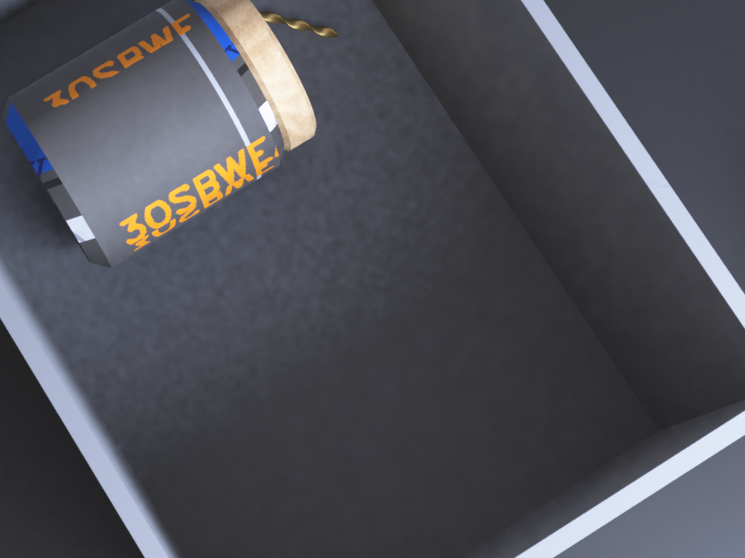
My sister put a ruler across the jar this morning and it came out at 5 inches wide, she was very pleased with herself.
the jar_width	5 inches.
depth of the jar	31 inches.
